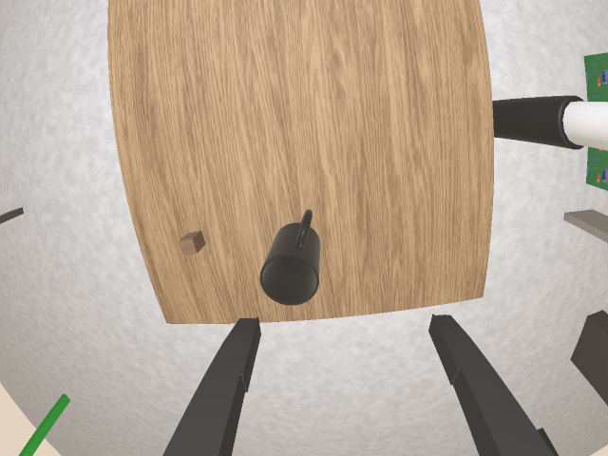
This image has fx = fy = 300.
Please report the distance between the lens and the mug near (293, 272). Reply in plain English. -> About 42 centimeters.
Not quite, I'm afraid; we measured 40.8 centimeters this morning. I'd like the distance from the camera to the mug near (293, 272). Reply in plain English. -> The stated value is 40.8 centimeters.
